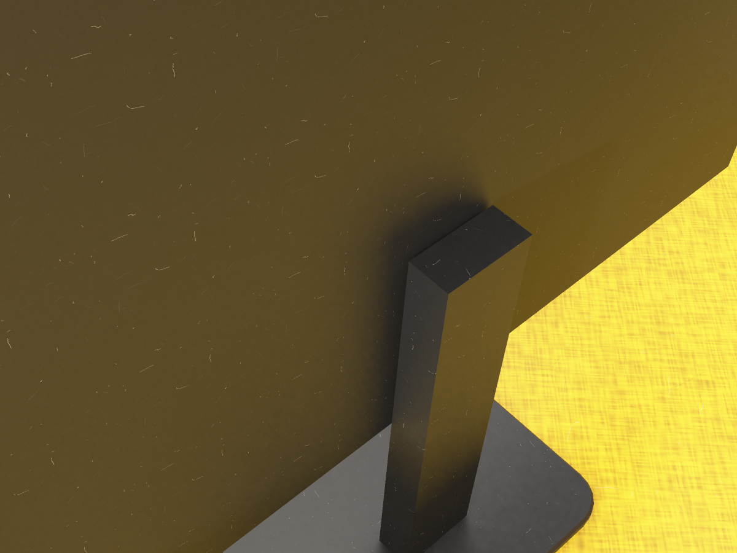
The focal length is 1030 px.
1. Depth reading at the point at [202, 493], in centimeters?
45.7 cm.
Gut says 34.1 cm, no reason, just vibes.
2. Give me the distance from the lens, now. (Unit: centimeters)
45.7 cm.
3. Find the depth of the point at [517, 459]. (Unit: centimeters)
70.7 cm.
